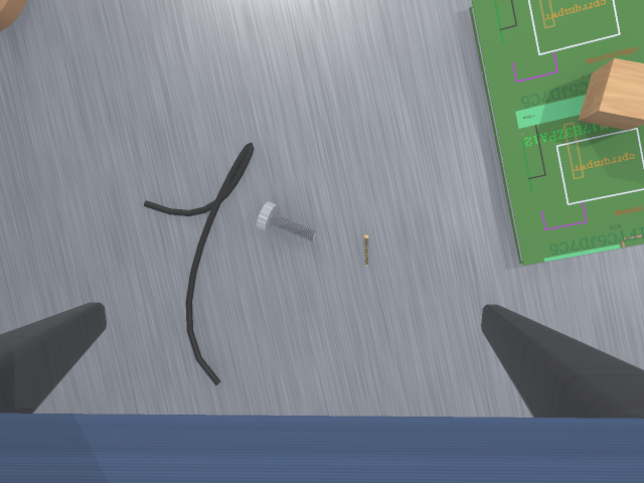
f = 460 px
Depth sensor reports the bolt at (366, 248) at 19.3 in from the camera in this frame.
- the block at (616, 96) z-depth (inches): 15.4
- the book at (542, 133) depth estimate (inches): 17.5
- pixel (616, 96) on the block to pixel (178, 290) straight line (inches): 18.6
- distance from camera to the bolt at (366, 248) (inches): 19.3
